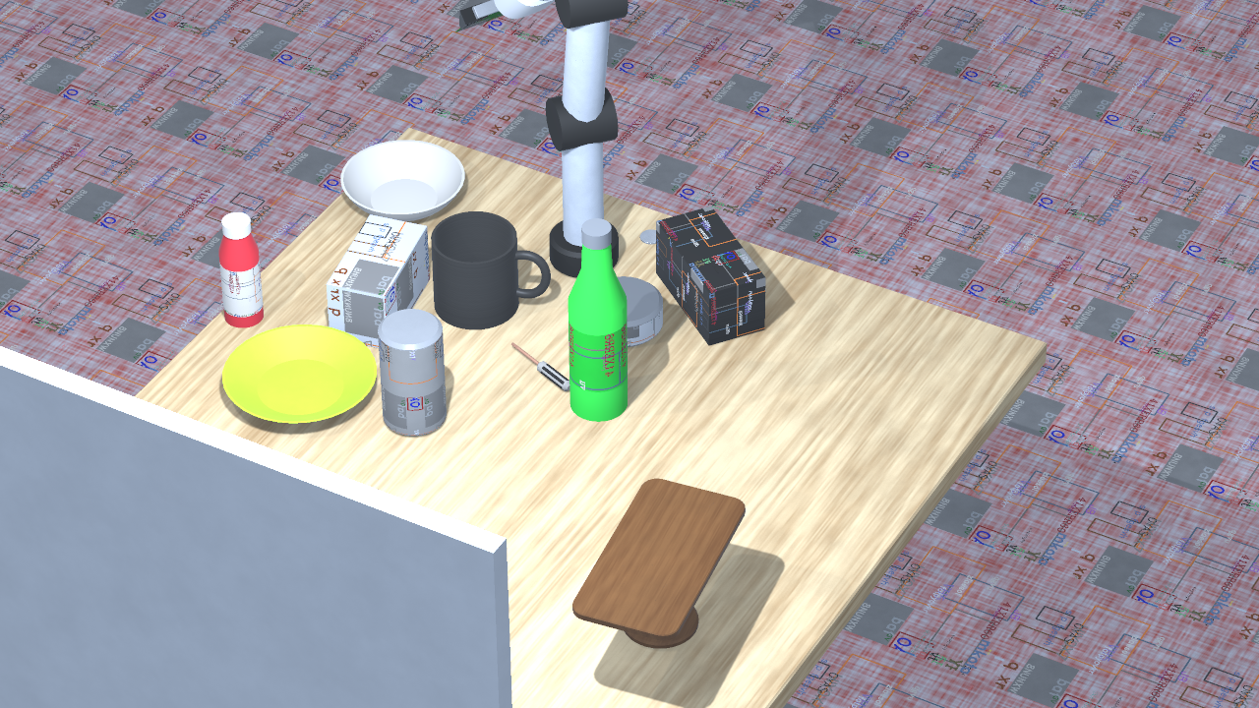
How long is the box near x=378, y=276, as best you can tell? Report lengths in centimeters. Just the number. 14
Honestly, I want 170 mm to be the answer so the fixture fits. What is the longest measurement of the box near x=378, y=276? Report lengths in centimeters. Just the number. 14
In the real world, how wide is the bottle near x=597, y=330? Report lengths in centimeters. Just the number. 6
